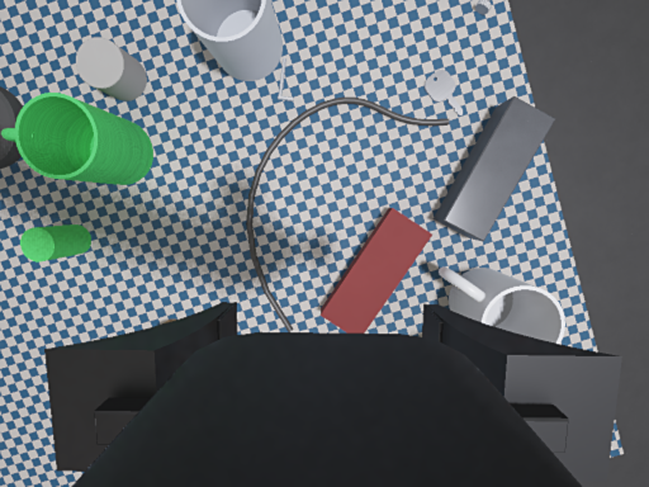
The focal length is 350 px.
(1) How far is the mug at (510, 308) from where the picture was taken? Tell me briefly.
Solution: Somewhere near 380 mm.
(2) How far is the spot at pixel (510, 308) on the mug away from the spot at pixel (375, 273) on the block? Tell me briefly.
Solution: Estimated: 157 mm.
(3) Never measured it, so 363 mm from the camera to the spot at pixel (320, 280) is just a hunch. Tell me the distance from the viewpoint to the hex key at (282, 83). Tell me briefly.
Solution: 360 mm or so.
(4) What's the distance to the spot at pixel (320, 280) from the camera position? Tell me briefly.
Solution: I'd say 385 mm.
